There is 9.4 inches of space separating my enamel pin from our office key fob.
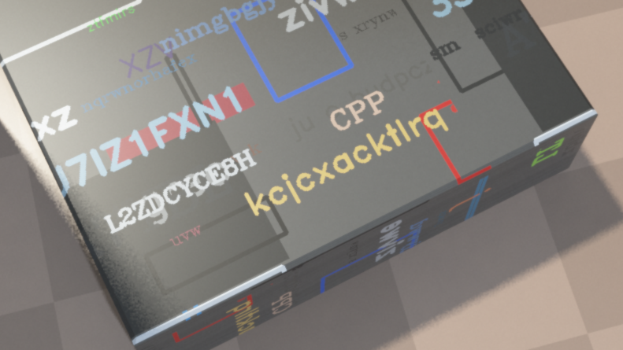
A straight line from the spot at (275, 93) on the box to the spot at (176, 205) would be 1 inch long.
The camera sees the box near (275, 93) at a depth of 7.8 inches.
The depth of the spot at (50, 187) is 8.6 inches.
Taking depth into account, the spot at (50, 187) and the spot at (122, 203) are 1.3 inches apart.
